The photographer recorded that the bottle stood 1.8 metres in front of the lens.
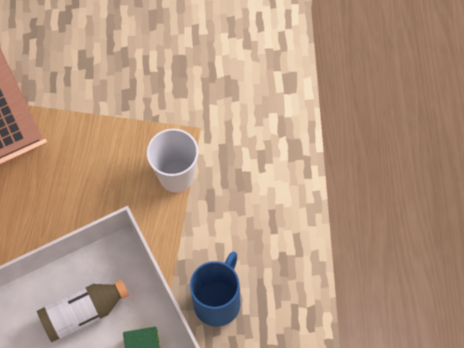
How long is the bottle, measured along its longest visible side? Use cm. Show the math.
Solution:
Depth ~ 180.0 cm (as stated)
Edge pixels: (43, 327), (125, 287)
Size in the image = sqrt((125 - 43)**2 + (327 - 287)**2) = 91 px
Focal length ~ 1130 px
Real size = depth * size in the image / focal length = 180.0 * 91 / 1130 = 14.5 cm
